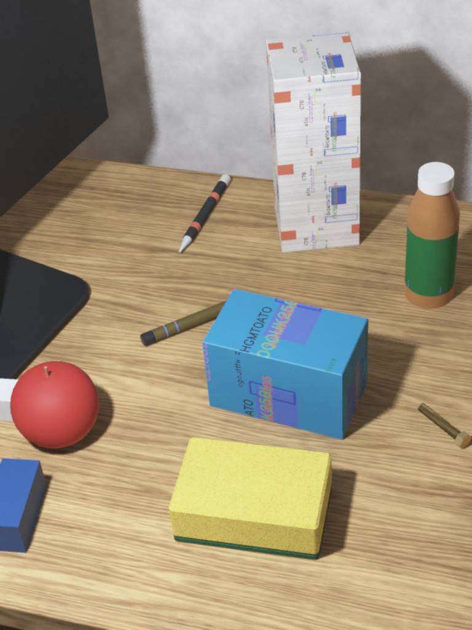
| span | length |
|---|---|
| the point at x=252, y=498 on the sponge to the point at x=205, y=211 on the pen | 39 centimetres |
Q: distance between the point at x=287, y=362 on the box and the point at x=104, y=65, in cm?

58 centimetres

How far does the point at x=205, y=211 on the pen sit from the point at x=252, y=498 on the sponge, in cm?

39 centimetres

